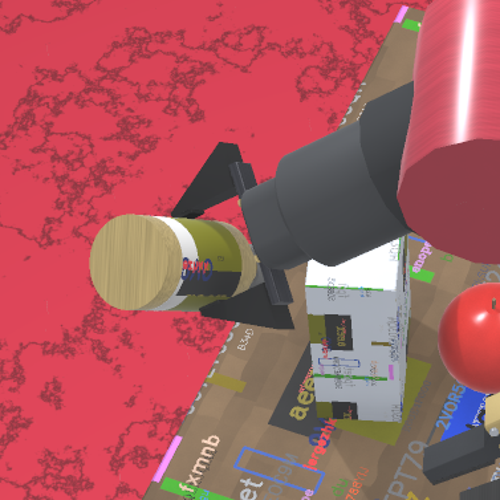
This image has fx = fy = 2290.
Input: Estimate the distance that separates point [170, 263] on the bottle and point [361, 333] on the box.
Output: About 28 cm.
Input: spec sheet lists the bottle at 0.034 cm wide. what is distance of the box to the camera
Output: About 155 cm.
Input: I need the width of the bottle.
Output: I think there's been a mix-up: it looks like 5 cm, not 0.034 cm.
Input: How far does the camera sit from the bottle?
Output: About 130 cm.
